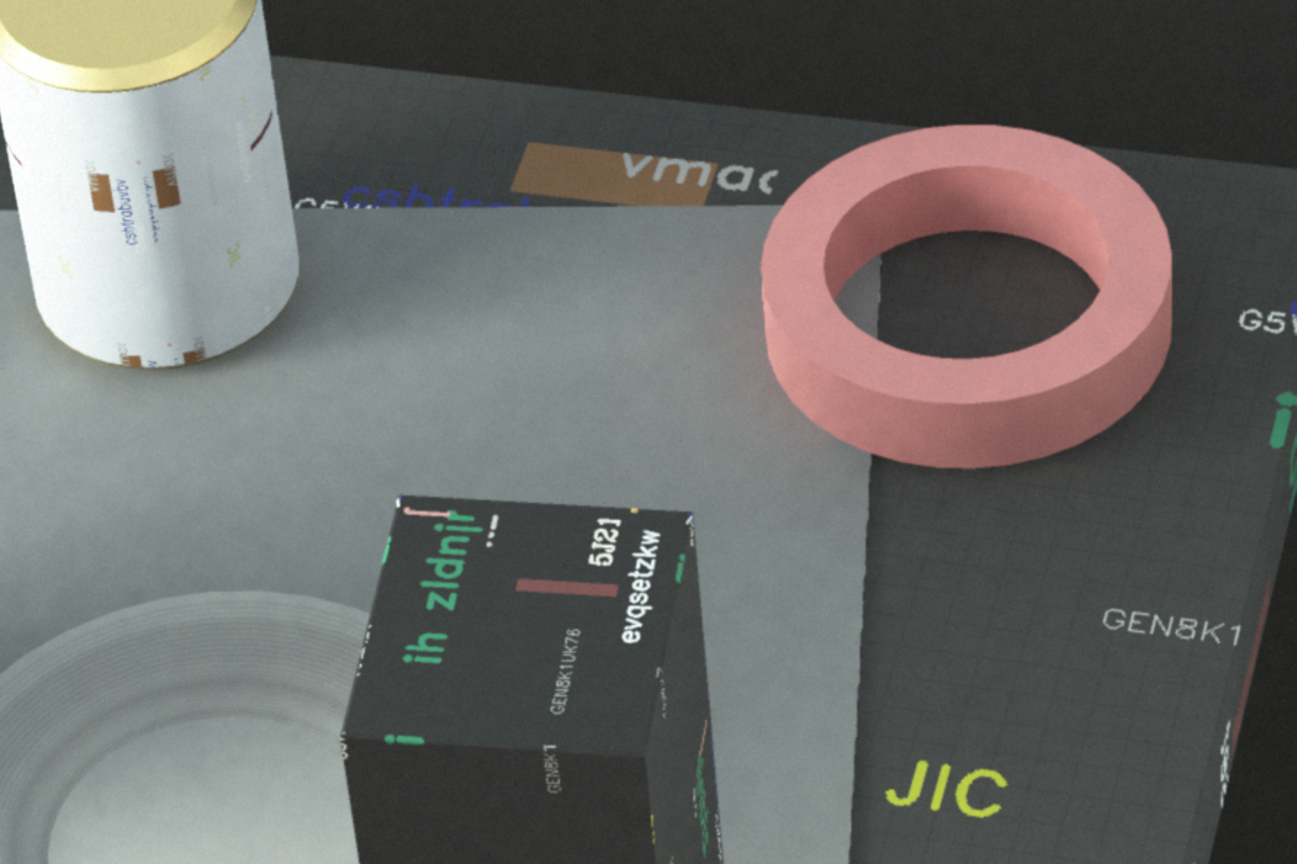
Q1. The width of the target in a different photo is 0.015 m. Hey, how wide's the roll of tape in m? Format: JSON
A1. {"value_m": 0.11}

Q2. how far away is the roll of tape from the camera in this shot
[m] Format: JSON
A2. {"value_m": 1.54}

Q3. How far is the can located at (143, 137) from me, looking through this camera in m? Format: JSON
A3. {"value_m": 1.56}

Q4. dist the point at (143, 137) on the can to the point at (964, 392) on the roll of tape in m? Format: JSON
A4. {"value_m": 0.23}

